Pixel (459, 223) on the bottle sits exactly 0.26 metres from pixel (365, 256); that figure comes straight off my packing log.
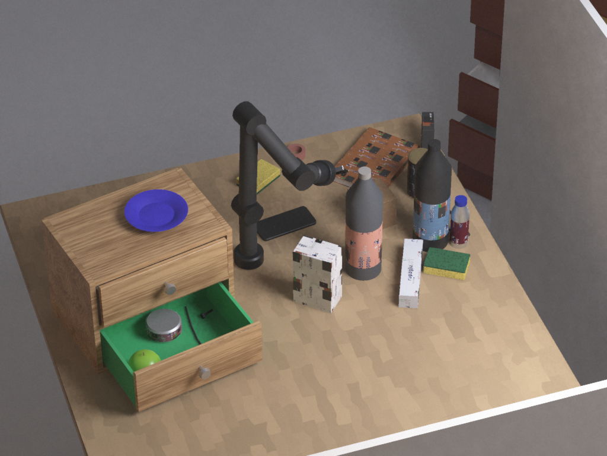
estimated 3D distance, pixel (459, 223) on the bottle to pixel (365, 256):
0.26 metres.
